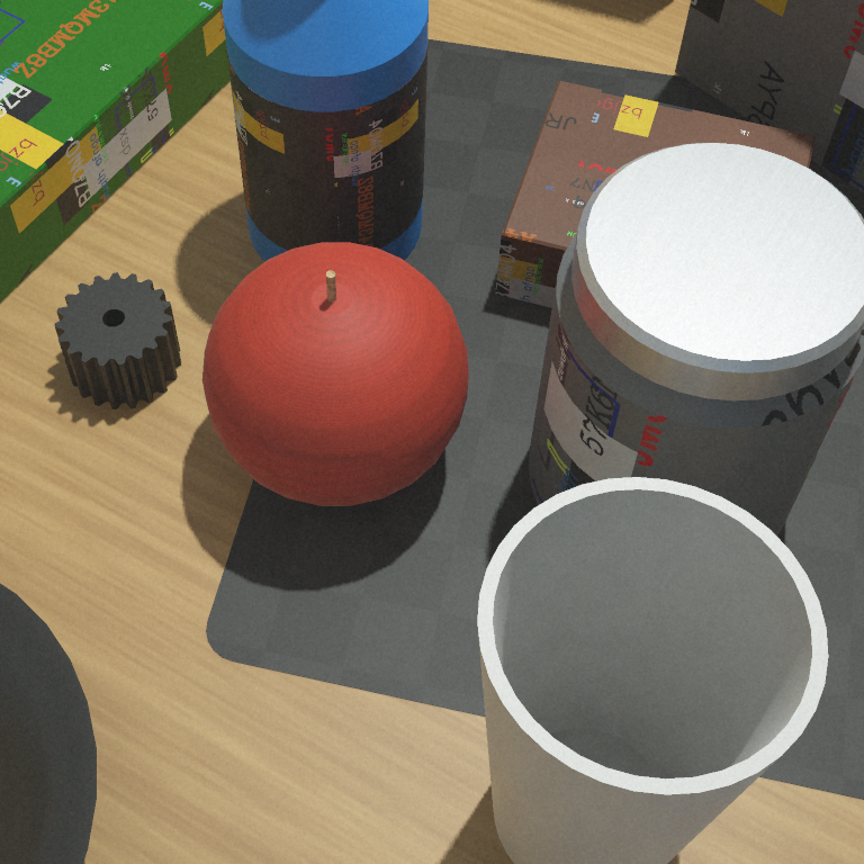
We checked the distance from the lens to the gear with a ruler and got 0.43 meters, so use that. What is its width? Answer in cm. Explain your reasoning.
Depth ≈ 43.0 cm (as stated)
Endpoints: (62, 353), (176, 329)
Apparent span = sqrt((176 - 62)^2 + (353 - 329)^2) = 116 px
Focal length ≈ 1420 px
Real span = depth * apparent span / focal length = 43.0 * 116 / 1420 = 3.5 cm
